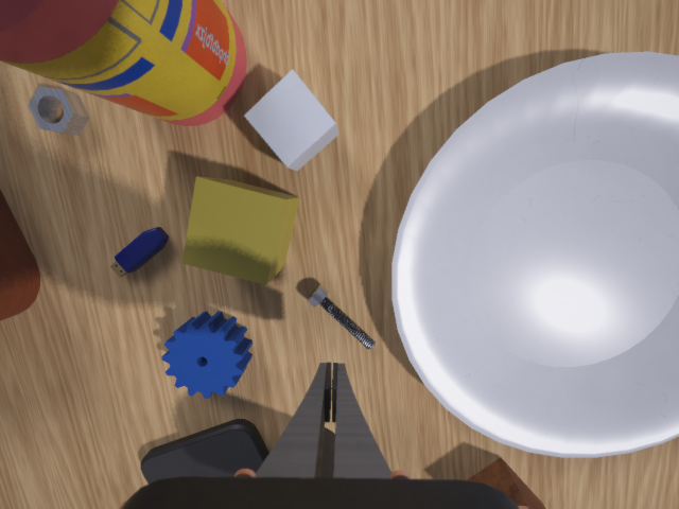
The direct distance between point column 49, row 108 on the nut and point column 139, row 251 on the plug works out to 8.1 centimetres.
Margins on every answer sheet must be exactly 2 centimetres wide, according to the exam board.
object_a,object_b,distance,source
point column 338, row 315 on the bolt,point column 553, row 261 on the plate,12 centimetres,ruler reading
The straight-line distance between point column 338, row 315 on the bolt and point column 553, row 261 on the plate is 12 centimetres.
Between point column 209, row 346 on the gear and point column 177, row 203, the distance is 8.2 centimetres.
